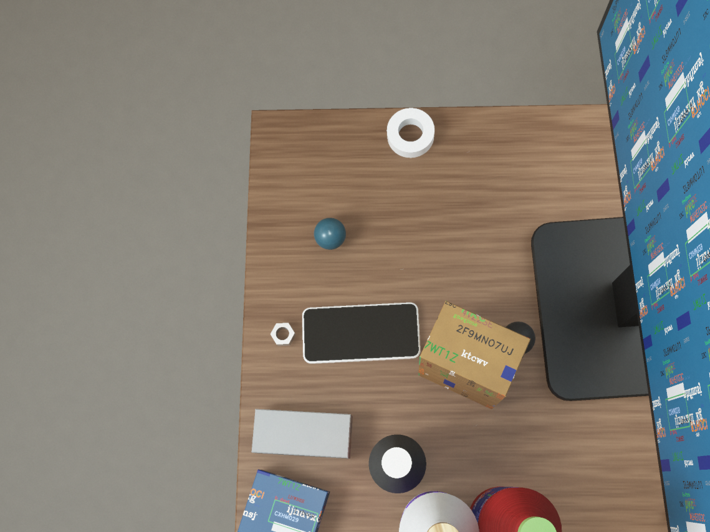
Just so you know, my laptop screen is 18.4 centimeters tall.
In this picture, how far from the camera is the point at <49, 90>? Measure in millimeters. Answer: About 2097 millimeters.
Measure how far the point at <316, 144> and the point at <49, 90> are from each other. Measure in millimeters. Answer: About 1229 millimeters.
